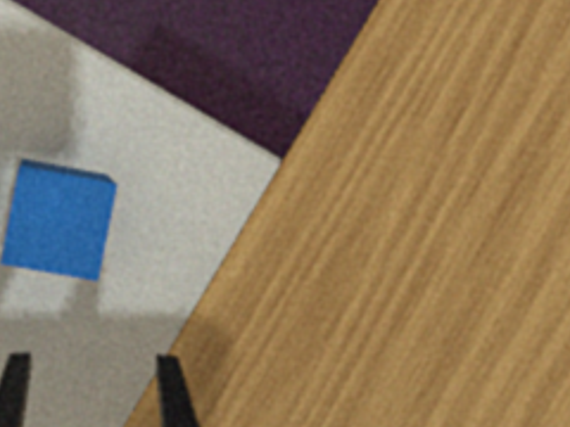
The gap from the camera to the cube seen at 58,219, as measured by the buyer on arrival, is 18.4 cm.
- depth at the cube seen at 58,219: 18.4 cm.
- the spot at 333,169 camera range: 23.8 cm.
